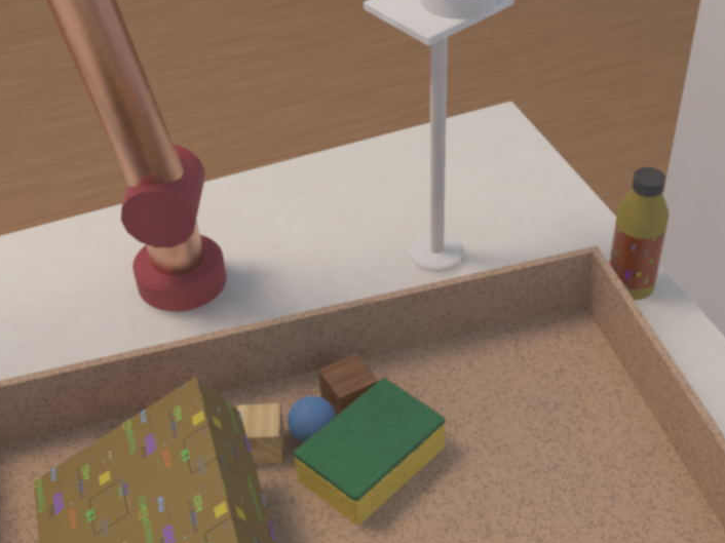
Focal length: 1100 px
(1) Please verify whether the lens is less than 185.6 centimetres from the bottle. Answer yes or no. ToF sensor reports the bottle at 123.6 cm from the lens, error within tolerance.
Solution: Yes.
